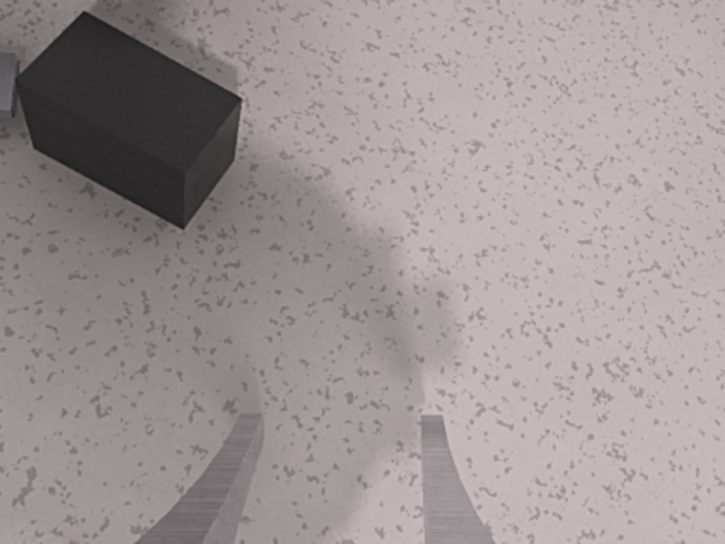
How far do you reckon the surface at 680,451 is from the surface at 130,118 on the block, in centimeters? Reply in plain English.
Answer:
Looks like 13.1 centimeters.
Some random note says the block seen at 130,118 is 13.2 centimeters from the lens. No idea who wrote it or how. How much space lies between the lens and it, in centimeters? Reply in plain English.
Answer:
Somewhere near 14.5 centimeters.
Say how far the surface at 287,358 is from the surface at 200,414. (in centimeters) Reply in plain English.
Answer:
Approximately 2 centimeters.
